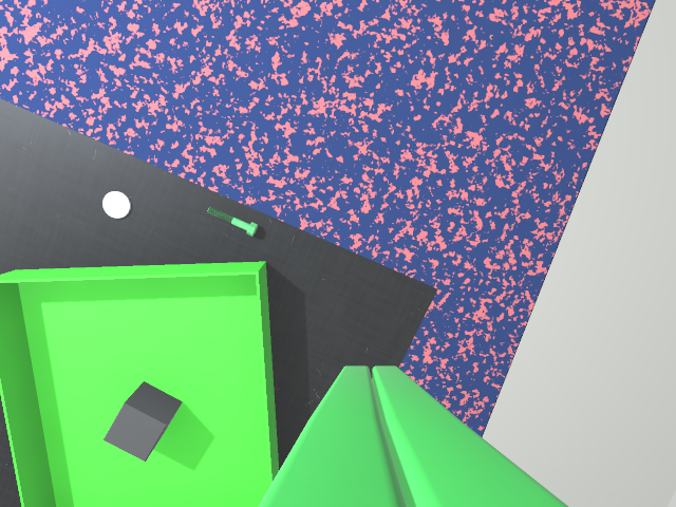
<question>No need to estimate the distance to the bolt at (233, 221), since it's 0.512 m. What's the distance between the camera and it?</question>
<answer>0.512 m</answer>
